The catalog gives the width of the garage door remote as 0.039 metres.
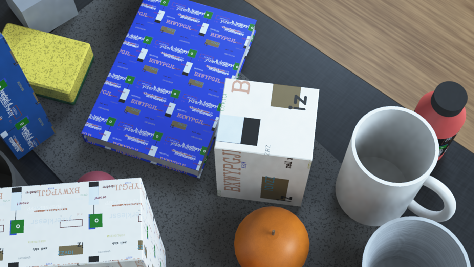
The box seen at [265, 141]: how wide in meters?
~0.083 metres
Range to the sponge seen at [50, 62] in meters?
~0.767 metres
